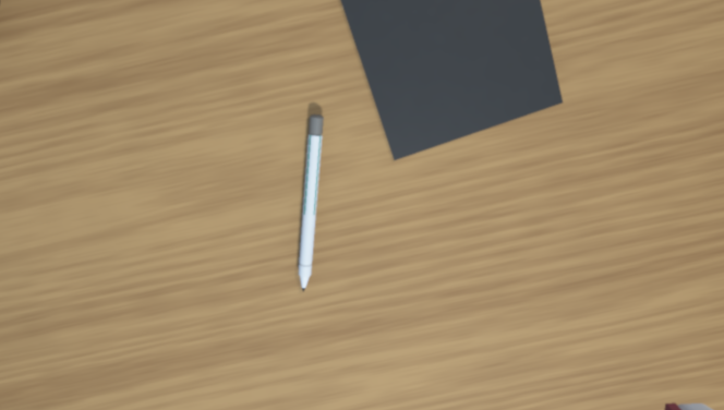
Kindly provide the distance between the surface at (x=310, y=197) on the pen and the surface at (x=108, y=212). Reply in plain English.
Looks like 13.1 cm.

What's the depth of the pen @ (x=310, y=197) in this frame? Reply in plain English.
Somewhere near 33.8 cm.

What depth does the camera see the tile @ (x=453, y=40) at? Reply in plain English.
The camera is 31.7 cm from the tile @ (x=453, y=40).

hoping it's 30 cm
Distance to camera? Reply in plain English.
It's about 31.7 cm away.

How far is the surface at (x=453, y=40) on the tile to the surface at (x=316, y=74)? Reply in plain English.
It comes to 8.3 cm.

